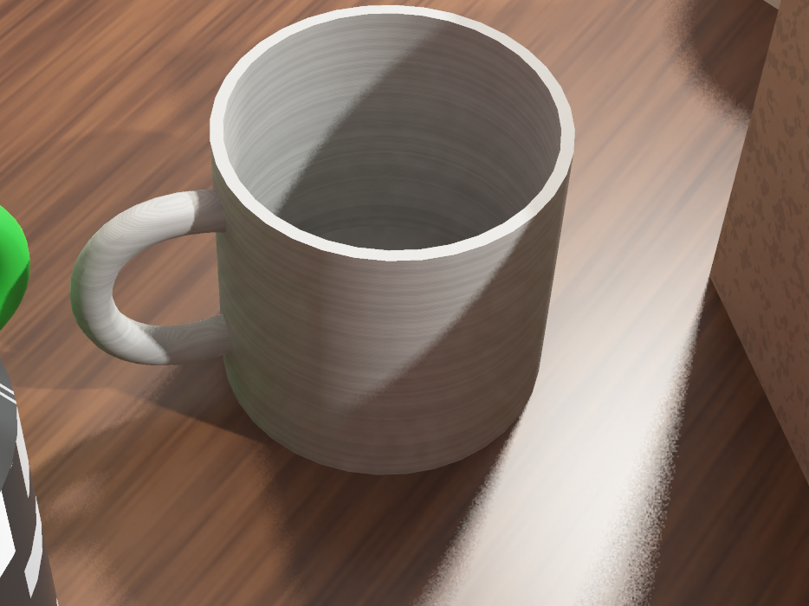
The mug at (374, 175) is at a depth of 19 in.
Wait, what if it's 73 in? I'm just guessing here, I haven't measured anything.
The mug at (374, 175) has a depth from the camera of 19 in.
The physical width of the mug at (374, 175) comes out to 4 in.
